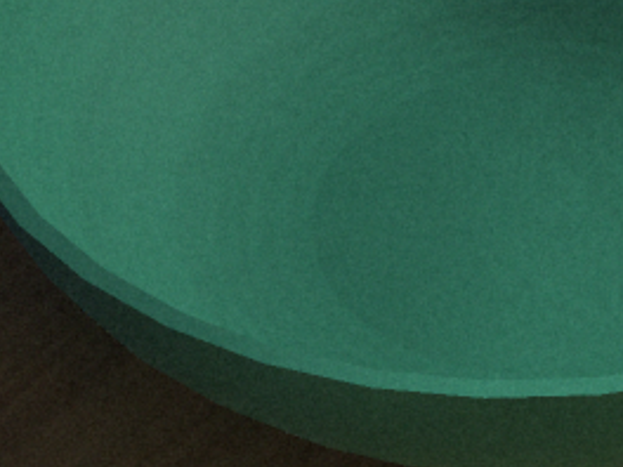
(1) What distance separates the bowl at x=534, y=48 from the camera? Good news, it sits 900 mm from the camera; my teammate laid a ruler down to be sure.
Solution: 900 mm, going by the figure you gave.
